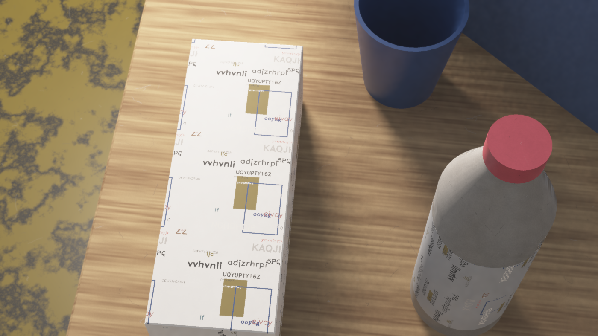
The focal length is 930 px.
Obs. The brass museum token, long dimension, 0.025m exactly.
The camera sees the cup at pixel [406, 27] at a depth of 0.668m.
